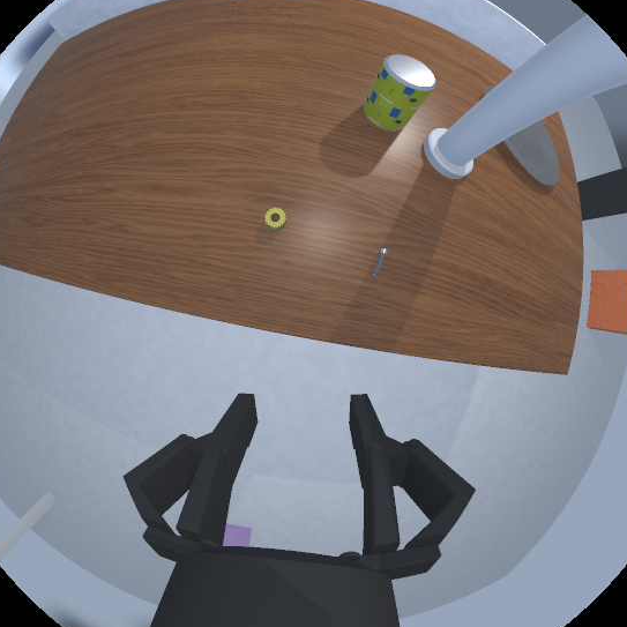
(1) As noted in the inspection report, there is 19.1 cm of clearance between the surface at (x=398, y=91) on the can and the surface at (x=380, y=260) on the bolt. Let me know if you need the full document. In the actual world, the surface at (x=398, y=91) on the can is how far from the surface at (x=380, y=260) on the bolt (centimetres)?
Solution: 19.1 cm
